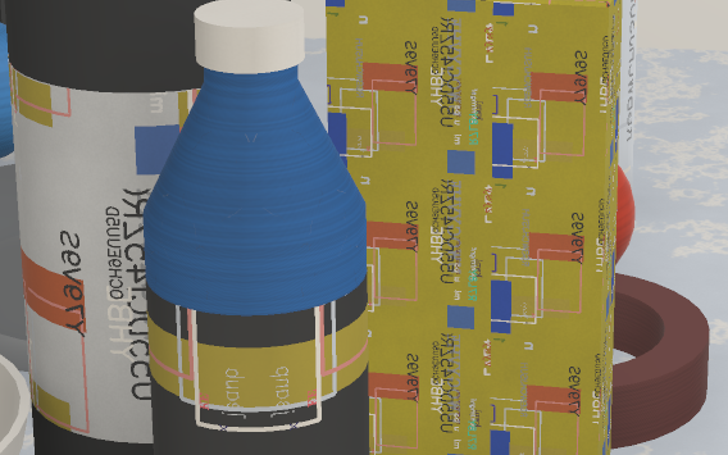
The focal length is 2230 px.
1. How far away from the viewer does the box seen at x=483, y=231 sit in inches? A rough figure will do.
approximately 27 inches
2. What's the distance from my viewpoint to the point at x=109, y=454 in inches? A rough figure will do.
approximately 28 inches
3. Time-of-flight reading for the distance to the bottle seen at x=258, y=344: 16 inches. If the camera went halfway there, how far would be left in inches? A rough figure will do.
8 inches
